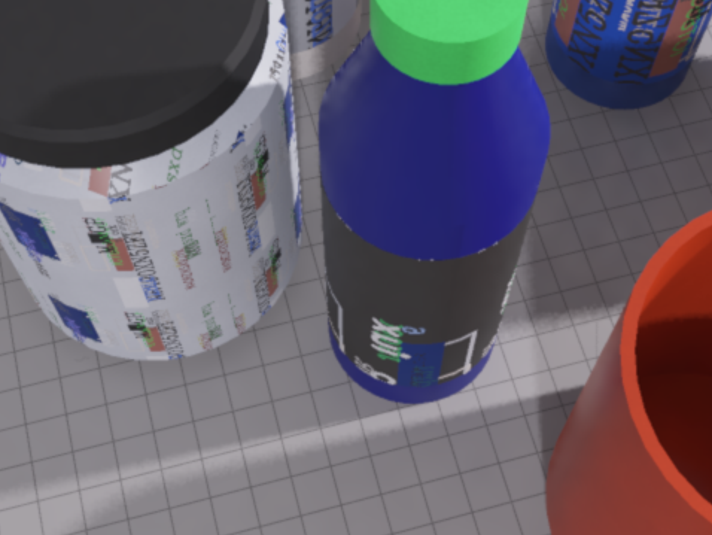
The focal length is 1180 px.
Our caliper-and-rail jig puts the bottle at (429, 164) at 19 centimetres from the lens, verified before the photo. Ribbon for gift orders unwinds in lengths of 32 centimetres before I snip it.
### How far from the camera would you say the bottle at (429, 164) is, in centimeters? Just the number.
19

